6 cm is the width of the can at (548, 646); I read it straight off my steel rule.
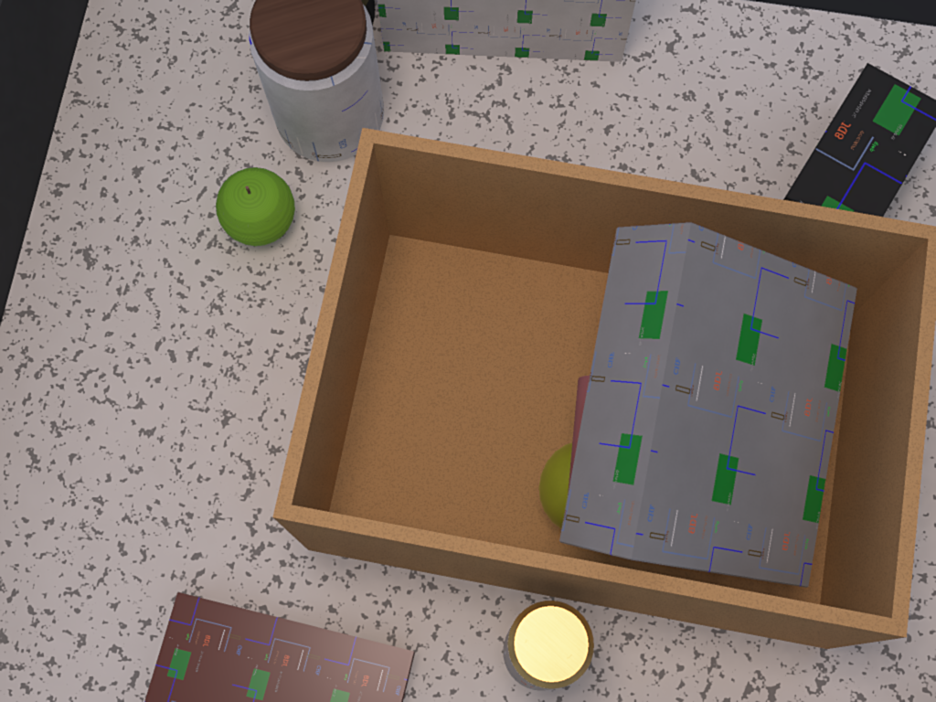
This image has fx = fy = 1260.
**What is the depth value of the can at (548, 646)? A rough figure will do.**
89 cm

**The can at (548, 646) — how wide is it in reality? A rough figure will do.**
6 cm

